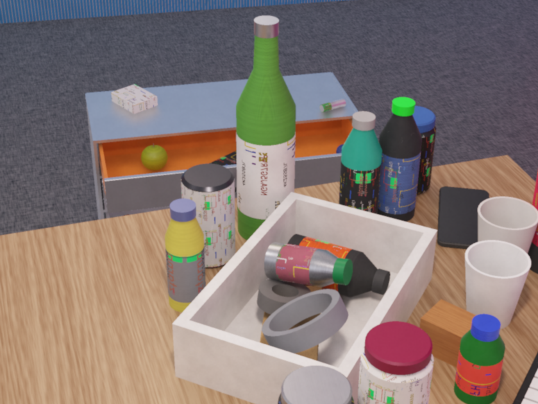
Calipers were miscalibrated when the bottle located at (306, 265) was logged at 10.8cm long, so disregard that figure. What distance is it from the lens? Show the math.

Physical size ~ 10.2 cm
Edge pixels: (265, 258), (351, 273)
Size in the image = sqrt((351 - 265)**2 + (273 - 258)**2) = 87 px
Focal length ~ 980 px
Distance = focal length * physical size / size in the image = 980 * 10.2 / 87 = 114.9 cm
